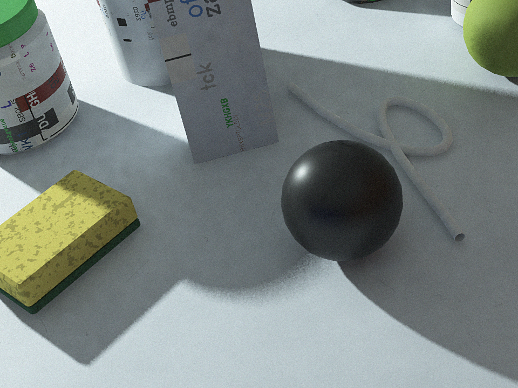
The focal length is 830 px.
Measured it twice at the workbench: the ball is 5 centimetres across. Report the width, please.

5 centimetres

